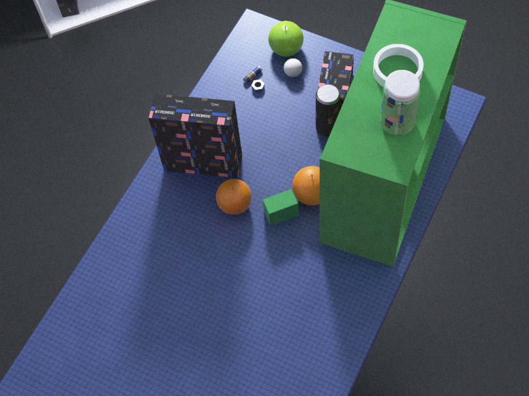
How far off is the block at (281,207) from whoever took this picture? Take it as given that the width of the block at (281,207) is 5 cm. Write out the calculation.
Physical size = 5.0 cm (as stated)
Endpoints: (265, 213), (296, 201)
Size in the image = √((296 - 265)² + (213 - 201)²) = 33 px
Focal length ≈ 910 px
Depth = focal length × physical size / size in the image = 910 × 5.0 / 33 = 137.9 cm
